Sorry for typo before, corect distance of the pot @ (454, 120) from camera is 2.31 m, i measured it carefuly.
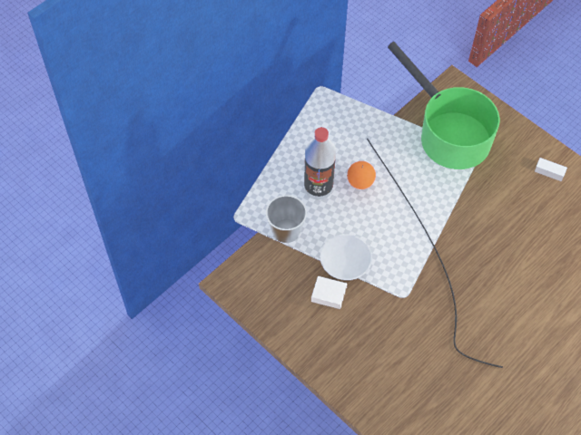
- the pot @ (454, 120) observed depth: 2.31 m.
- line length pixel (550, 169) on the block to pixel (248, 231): 1.07 m.
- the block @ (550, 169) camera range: 2.22 m.
